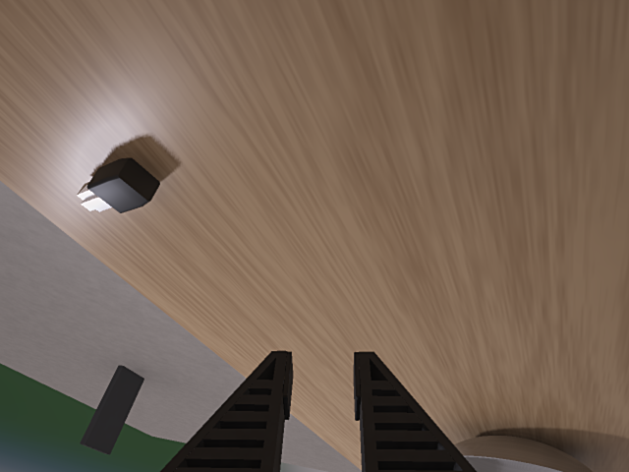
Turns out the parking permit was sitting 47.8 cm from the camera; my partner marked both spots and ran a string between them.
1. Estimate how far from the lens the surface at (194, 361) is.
The scene depth at the surface at (194, 361) is 279.9 cm.
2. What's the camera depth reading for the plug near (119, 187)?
Measured from the camera, the plug near (119, 187) is 18.9 cm away.
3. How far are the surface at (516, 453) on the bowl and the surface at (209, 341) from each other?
A string stretched from the surface at (516, 453) on the bowl to the surface at (209, 341) would measure 22.6 cm.
